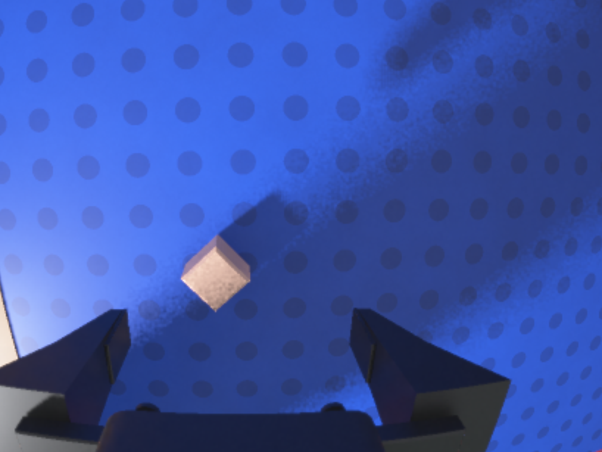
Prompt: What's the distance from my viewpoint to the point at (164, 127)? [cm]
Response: It's roughly 18.3 cm from the lens.

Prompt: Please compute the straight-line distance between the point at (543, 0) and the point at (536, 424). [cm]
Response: I get 27.1 cm.

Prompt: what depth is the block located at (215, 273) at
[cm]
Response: I'd estimate 18.2 cm.

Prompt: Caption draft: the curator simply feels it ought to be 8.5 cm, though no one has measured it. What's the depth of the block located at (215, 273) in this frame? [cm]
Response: The depth is 18.2 cm.

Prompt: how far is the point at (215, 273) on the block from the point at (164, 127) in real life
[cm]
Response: Looks like 6.8 cm.

